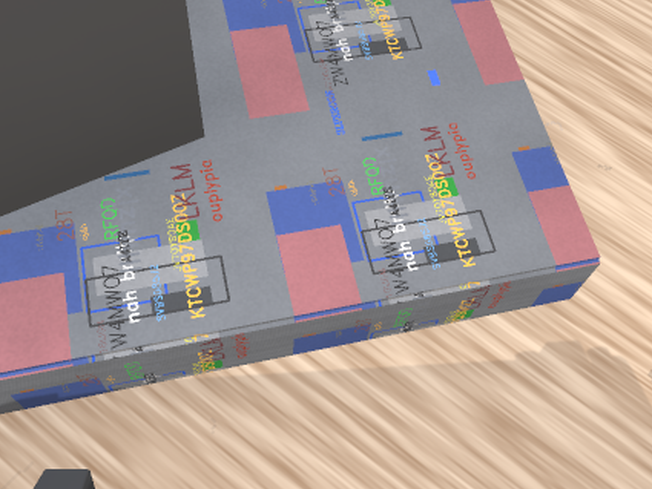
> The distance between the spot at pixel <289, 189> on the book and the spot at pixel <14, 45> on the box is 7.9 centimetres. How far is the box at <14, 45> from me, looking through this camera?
The range from the camera to the box at <14, 45> is 15.8 centimetres.
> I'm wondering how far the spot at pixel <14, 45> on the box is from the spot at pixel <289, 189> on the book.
In the real scene, the spot at pixel <289, 189> on the book and the spot at pixel <14, 45> on the box are separated by 7.9 centimetres, point to point.
